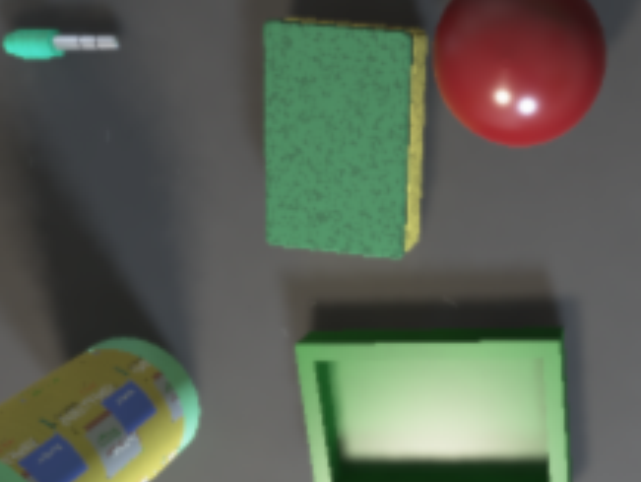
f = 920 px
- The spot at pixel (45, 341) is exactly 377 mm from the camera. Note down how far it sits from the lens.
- 377 mm
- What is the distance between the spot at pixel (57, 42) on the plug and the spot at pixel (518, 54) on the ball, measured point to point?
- About 166 mm
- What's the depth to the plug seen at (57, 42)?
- About 335 mm
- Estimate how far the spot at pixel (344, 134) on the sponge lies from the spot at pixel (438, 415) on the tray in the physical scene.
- About 108 mm
